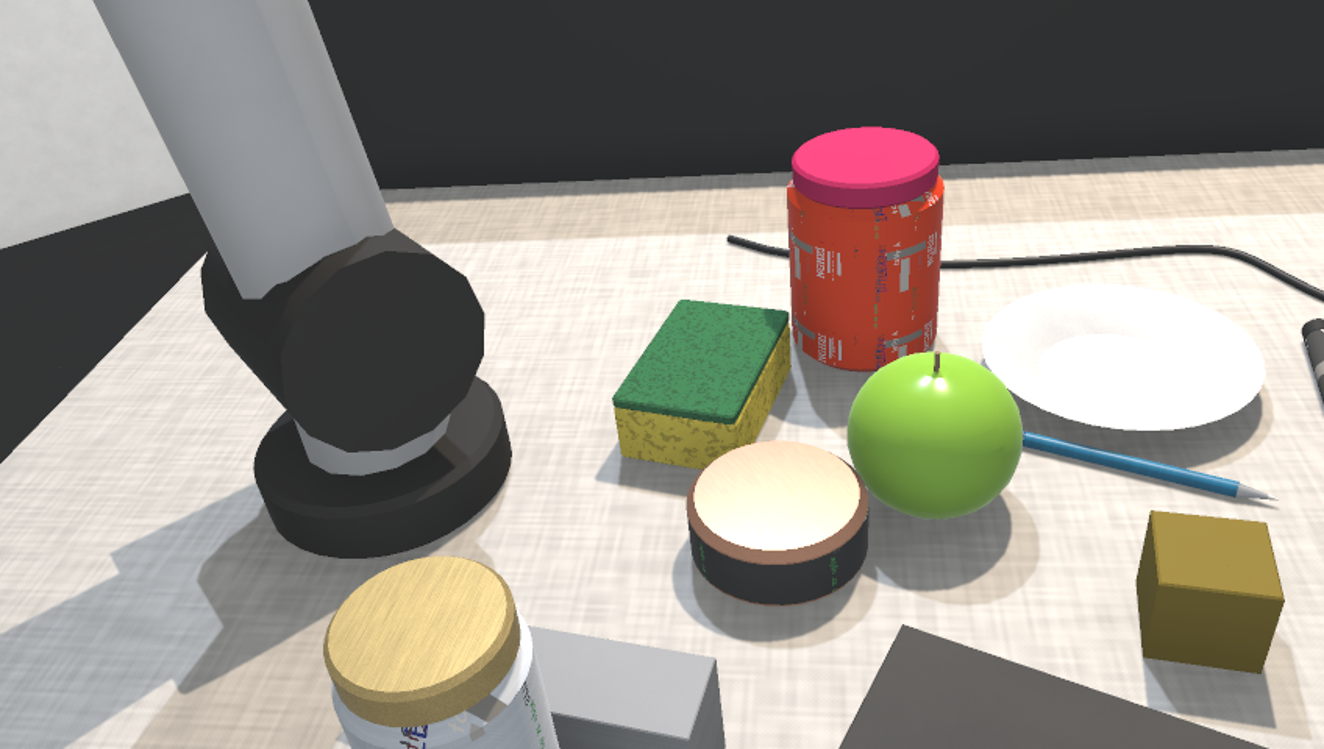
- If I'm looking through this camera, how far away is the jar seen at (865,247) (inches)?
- About 22.7 in.
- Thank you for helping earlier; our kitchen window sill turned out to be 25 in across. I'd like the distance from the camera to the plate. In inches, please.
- About 24 in.
